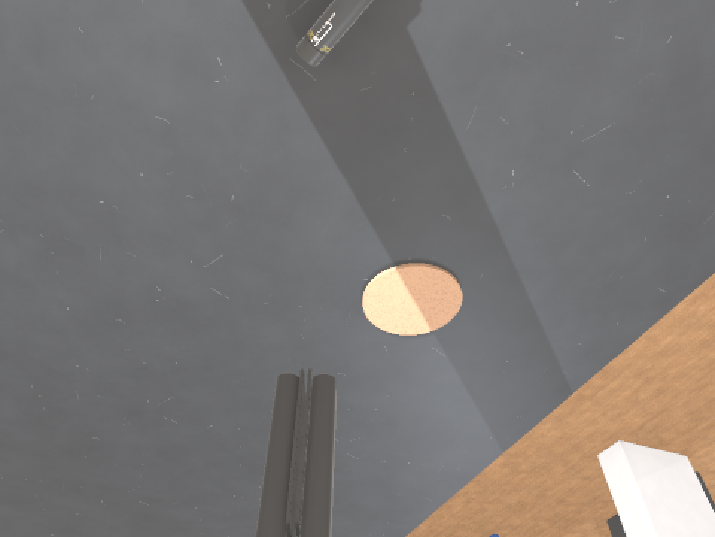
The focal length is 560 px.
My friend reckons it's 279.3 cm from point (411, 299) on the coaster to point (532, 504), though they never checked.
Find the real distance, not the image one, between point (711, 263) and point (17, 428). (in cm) about 78.7 cm
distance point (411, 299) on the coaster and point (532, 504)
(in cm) about 249.2 cm
